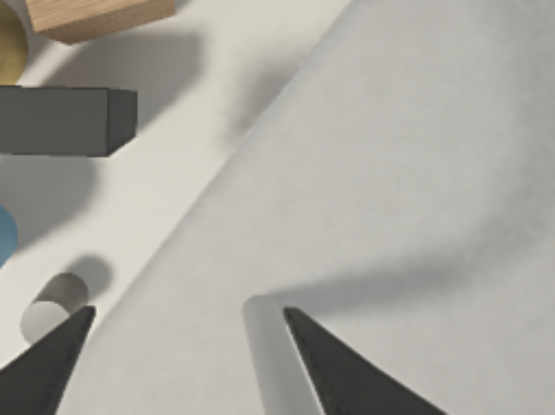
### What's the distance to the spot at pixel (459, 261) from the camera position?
124.2 centimeters

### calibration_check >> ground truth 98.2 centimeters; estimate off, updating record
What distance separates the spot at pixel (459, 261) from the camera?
98.2 centimeters

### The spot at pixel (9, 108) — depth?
12.9 centimeters

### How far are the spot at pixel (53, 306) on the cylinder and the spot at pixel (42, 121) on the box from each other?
9.5 centimeters

